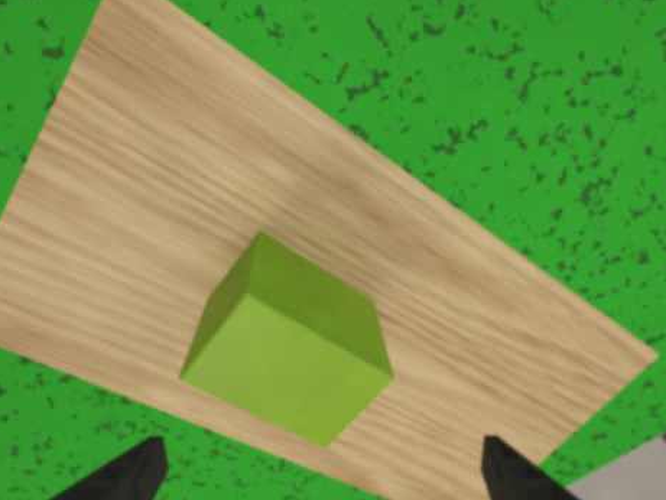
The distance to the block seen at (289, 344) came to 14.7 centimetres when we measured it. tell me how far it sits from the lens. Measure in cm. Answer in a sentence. The depth is 14.7 centimetres.
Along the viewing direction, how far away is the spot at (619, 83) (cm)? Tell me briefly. 16.8 centimetres from the camera.
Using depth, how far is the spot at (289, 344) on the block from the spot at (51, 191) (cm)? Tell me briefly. Straight line: 10.6 centimetres.
